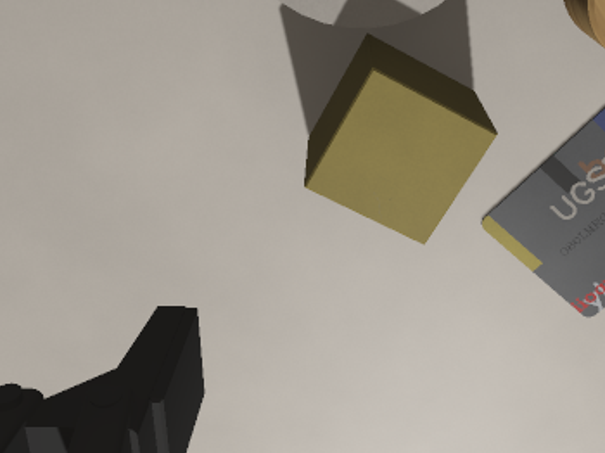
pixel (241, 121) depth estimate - 224 mm
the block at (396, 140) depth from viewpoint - 186 mm
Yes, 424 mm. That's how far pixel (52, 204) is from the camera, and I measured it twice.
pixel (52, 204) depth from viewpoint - 424 mm
